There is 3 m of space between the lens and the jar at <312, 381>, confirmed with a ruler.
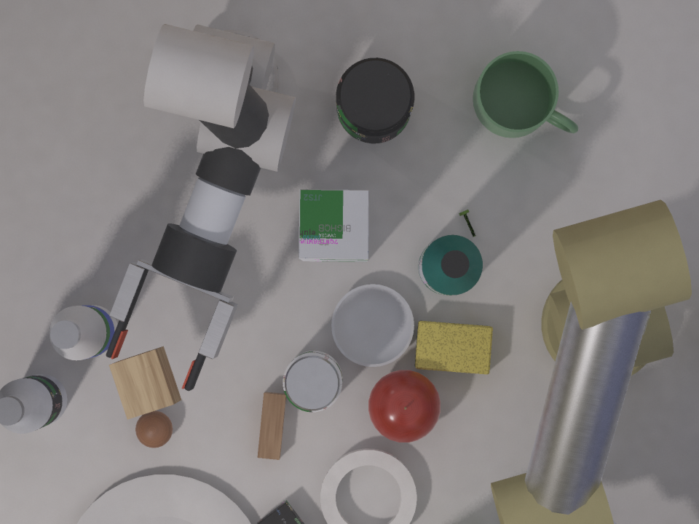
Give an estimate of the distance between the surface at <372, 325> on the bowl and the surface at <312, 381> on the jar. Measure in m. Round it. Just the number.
0.2
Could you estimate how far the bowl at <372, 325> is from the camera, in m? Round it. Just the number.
3.2
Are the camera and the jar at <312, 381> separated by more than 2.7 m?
yes
